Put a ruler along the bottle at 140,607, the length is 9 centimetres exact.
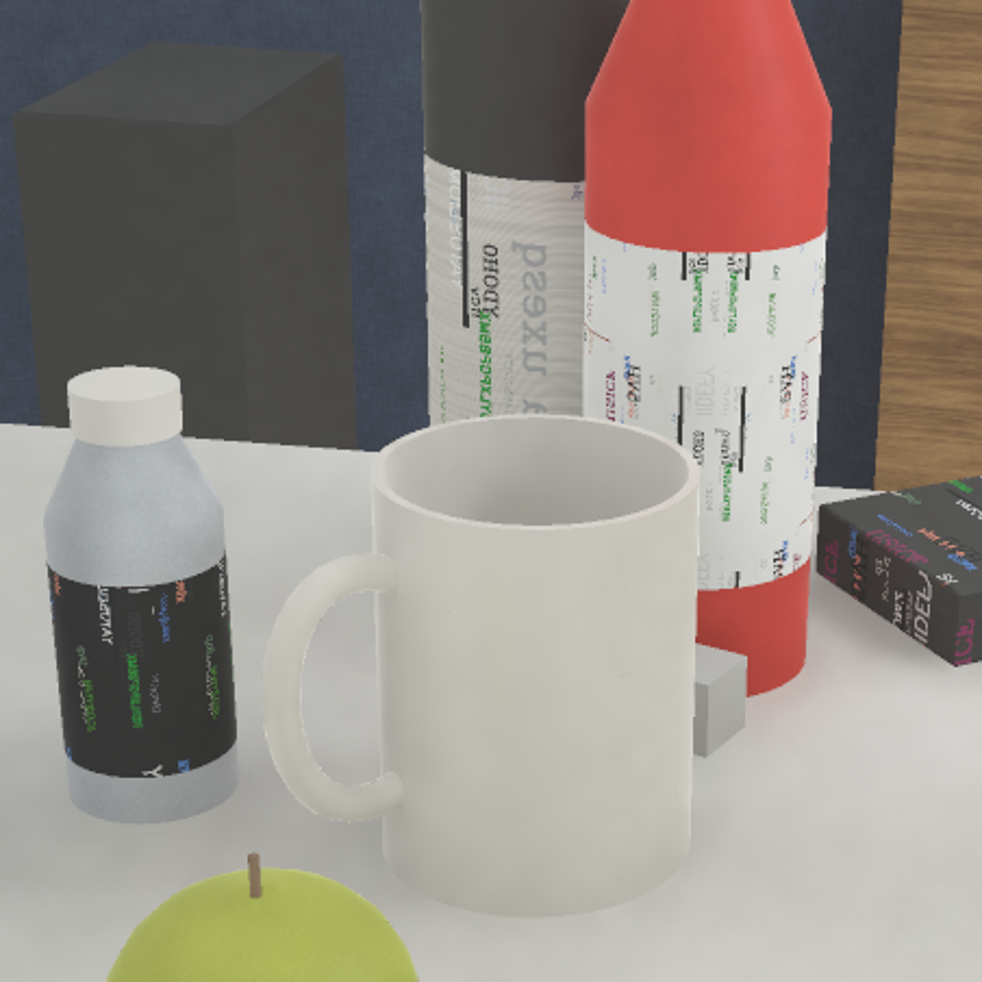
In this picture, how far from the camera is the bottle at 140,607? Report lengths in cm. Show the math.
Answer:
Actual span = 9.0 cm (your figure)
Opposite edges: (122, 367), (155, 822)
Span in pixels = √((155 - 122)² + (822 - 367)²) = 456 px
Focal length ≈ 2370 px
Distance = focal length · actual span / span in pixels = 2370 · 9.0 / 456 = 46.8 cm
